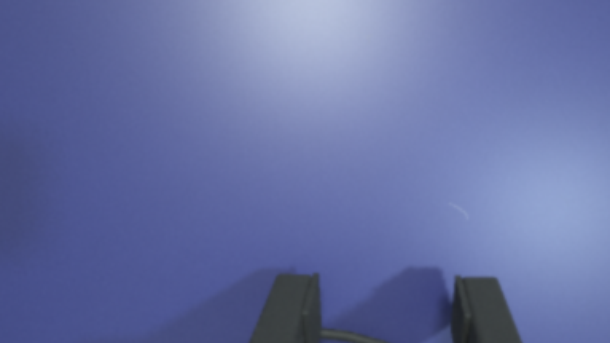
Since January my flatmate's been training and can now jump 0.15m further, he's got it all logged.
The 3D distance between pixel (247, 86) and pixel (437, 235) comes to 0.07m.
